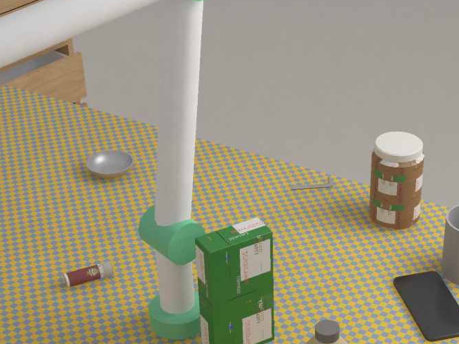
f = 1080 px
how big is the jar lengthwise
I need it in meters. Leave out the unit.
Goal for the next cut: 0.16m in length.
0.15

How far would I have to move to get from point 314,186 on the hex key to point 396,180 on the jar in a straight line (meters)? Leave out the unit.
0.2

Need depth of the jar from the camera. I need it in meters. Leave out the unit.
1.63

